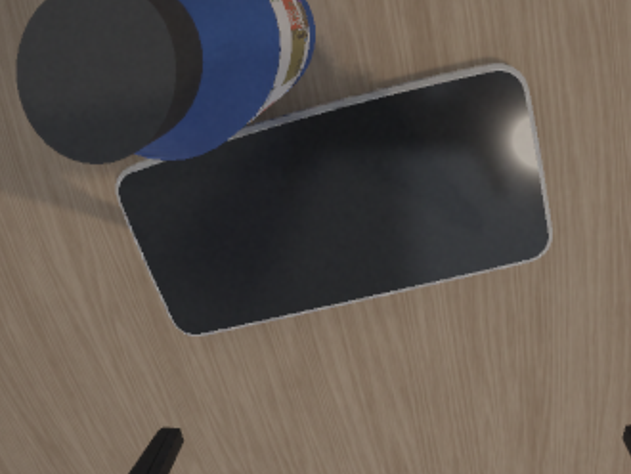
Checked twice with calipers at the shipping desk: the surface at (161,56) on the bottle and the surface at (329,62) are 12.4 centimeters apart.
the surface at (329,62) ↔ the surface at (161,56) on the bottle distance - 12.4 centimeters
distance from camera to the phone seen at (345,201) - 22 centimeters
